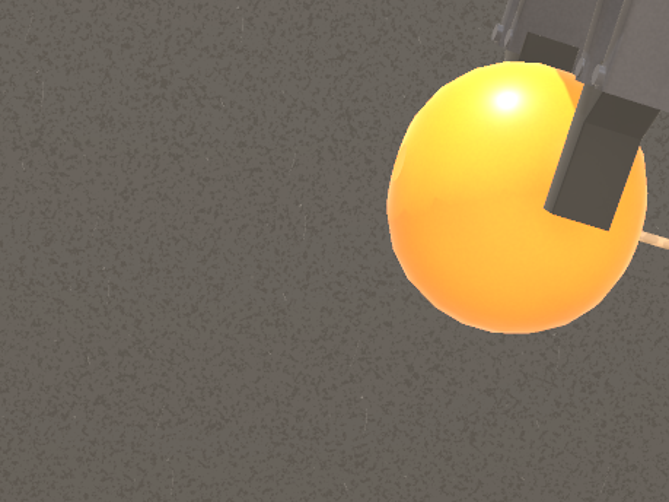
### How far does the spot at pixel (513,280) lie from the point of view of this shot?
608 mm

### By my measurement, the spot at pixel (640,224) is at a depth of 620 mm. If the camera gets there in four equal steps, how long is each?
155 mm

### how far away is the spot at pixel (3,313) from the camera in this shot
2821 mm

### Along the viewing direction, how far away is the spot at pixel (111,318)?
2830 mm

